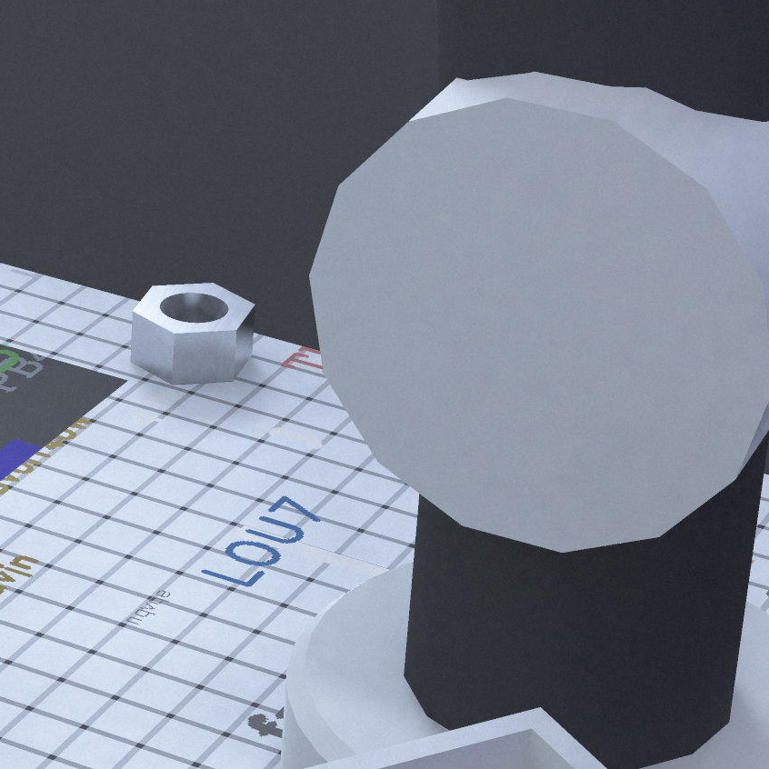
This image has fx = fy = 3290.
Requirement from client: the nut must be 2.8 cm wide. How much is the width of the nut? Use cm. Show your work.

Distance from the camera ≈ 97.0 cm
Edges: (132, 334), (253, 334)
Size in the image = 253 - 132 = 121 px
True size = distance from the camera × size in the image / focal length = 97.0 × 121 / 3290 = 3.6 cm
